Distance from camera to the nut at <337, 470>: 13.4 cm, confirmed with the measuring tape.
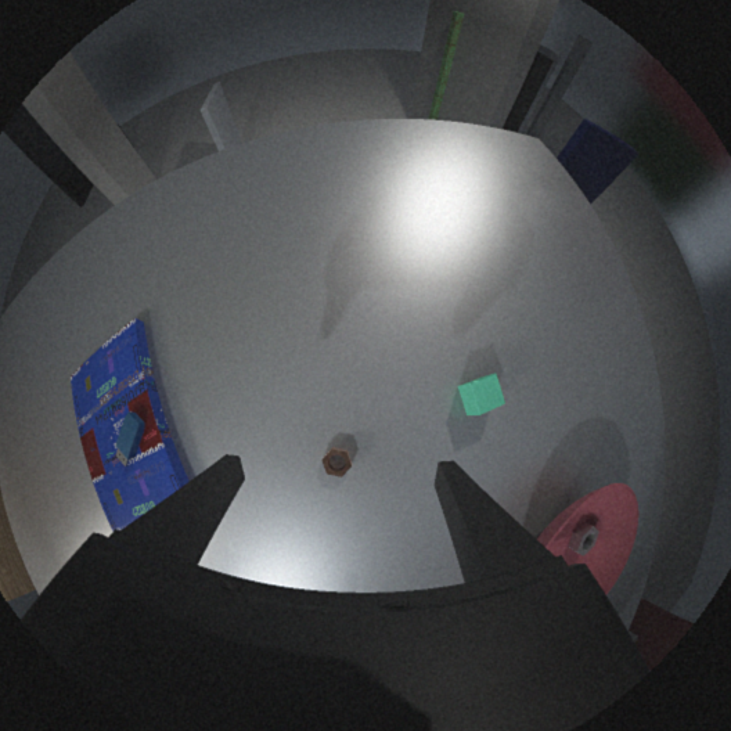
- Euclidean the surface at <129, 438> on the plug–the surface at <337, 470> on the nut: 13.5 cm
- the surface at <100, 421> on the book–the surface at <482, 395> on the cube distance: 26 cm
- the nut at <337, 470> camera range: 13.4 cm
